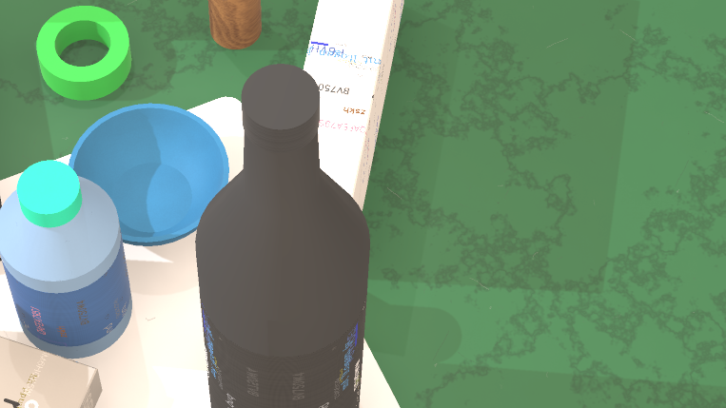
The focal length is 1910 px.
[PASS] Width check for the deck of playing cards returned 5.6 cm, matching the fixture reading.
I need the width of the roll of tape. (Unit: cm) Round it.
5 cm
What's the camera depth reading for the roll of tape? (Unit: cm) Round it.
110 cm
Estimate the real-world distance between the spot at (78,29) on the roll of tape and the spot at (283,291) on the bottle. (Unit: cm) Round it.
35 cm
